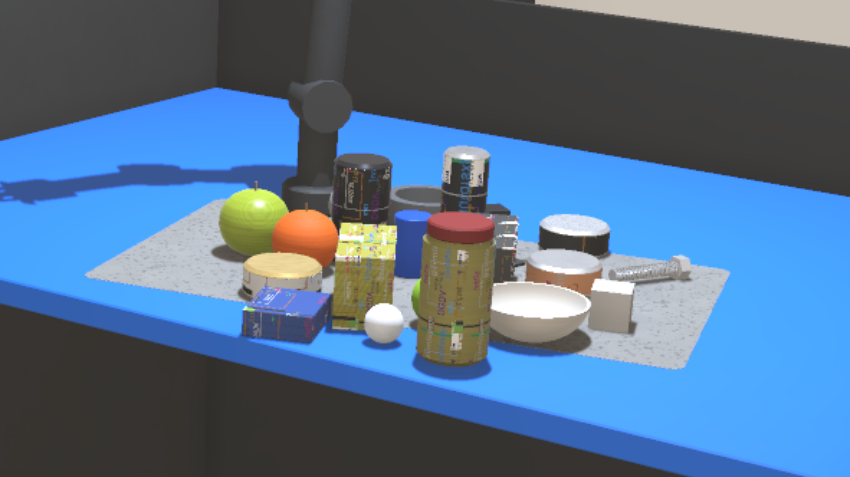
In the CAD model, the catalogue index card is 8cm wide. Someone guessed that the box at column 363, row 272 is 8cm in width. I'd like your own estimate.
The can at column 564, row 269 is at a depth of 195cm.
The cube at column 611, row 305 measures 4cm across.
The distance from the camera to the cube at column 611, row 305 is 186cm.
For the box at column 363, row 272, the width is 6cm.
